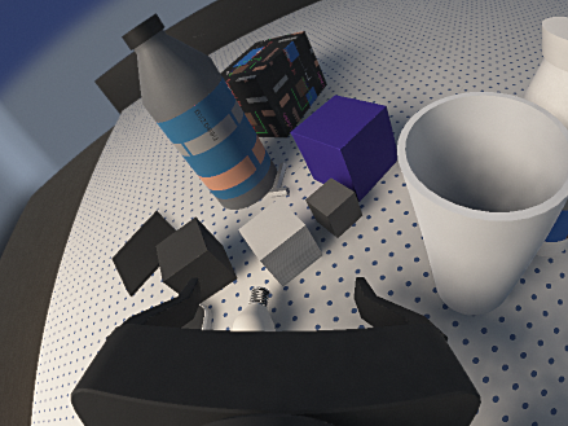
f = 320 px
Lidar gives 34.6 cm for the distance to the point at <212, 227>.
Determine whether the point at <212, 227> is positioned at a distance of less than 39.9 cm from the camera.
yes
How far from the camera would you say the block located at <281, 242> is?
23.2 cm
